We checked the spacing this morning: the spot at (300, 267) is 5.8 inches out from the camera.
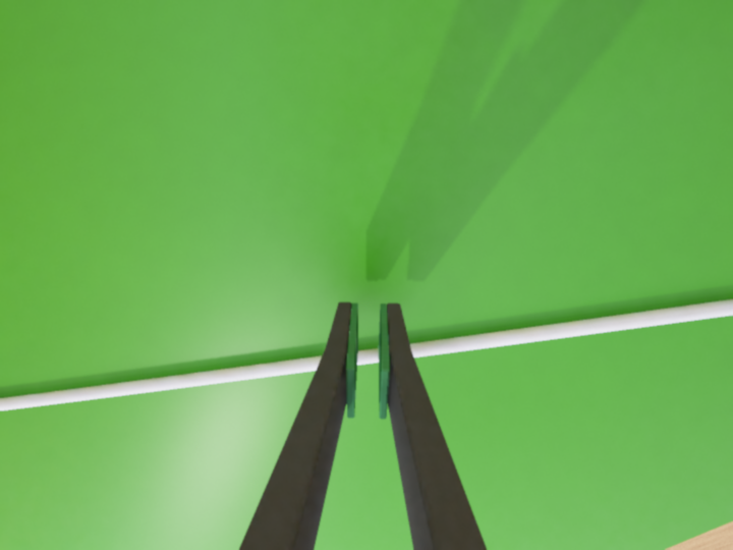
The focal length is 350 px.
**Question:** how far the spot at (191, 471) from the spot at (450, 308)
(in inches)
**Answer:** roughly 8.3 inches

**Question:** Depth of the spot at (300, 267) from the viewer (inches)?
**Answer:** 5.8 inches

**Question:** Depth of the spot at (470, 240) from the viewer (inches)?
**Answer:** roughly 5.5 inches

